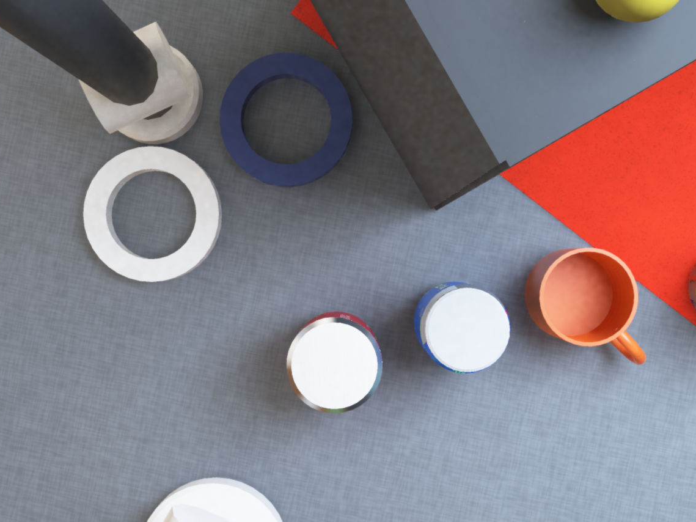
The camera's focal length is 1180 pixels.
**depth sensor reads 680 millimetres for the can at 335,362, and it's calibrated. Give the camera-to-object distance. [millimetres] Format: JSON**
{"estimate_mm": 680}

